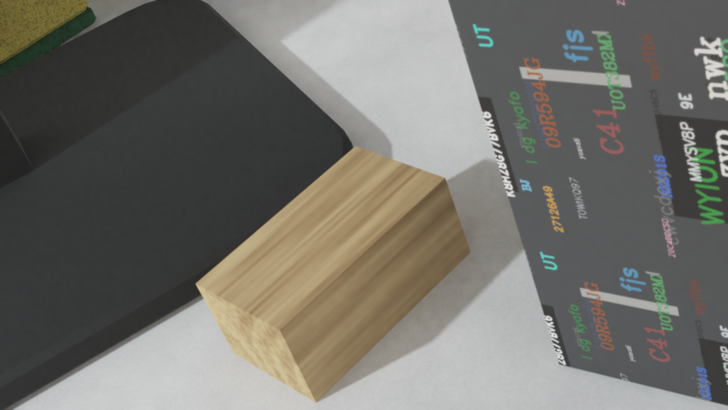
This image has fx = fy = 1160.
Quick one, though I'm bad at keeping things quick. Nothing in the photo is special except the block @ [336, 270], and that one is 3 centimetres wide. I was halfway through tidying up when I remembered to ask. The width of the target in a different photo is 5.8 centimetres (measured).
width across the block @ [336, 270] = 3 centimetres
